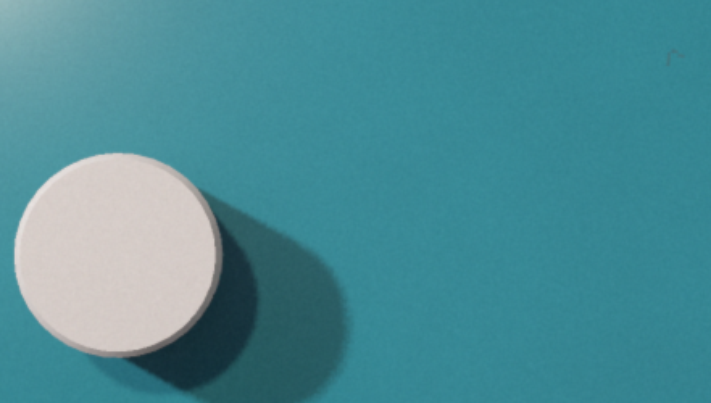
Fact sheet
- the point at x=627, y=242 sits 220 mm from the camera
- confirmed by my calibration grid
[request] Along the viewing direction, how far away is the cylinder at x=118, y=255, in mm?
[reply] 189 mm
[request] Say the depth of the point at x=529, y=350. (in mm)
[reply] 217 mm
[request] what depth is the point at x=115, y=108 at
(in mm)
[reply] 211 mm
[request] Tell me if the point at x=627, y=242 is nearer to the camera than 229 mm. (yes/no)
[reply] Yes
